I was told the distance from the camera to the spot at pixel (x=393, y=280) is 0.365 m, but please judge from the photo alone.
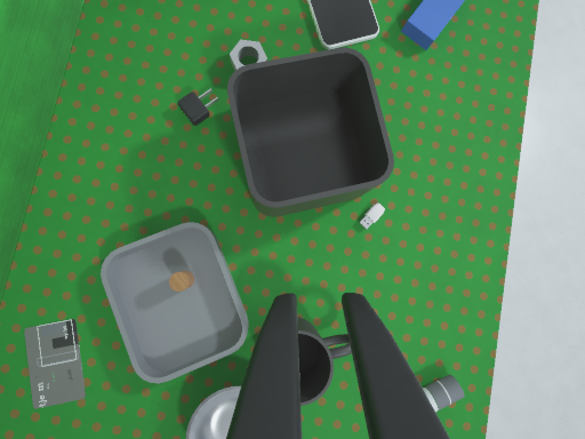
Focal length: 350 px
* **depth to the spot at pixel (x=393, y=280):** 0.423 m
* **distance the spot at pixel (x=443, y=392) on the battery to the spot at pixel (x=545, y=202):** 0.966 m
